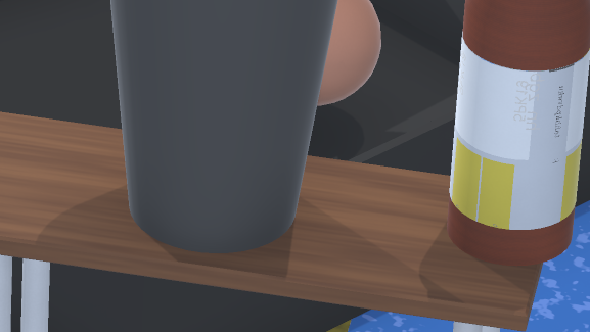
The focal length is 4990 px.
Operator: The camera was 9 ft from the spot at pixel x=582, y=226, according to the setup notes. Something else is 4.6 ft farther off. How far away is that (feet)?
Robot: 13.6
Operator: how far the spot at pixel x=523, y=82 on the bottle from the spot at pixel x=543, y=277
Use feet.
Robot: 1.5
